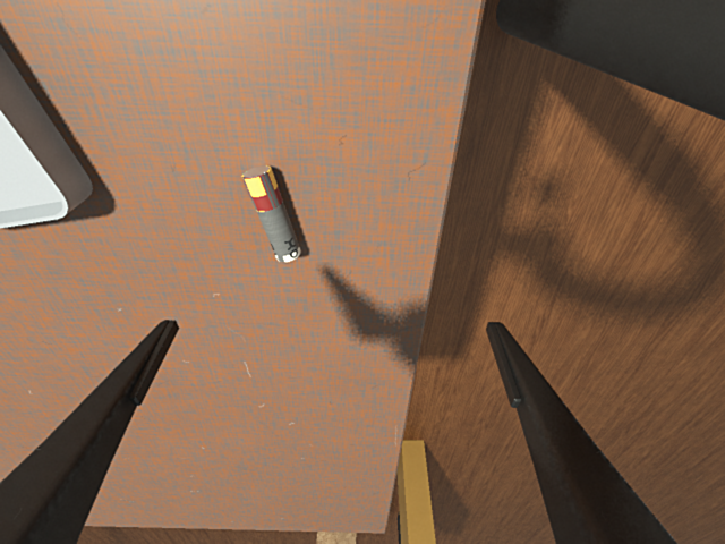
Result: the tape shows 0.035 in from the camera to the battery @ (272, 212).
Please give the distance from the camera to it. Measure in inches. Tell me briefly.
That 0.035 in doesn't fit this picture. I'd estimate 7.2 in.
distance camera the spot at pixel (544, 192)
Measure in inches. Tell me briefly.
I'd say 40.2 in.
